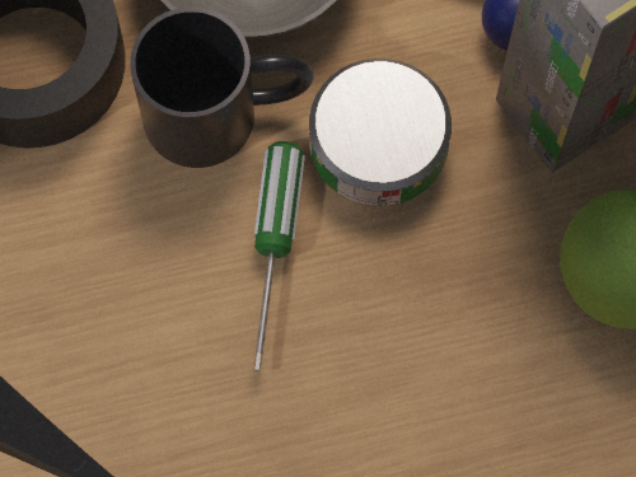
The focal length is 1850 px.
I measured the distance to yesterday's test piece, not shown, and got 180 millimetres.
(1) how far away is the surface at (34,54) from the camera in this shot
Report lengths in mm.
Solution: 1142 millimetres
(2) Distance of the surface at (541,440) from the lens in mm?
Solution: 1067 millimetres
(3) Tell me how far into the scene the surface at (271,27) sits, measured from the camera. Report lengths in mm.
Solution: 1128 millimetres
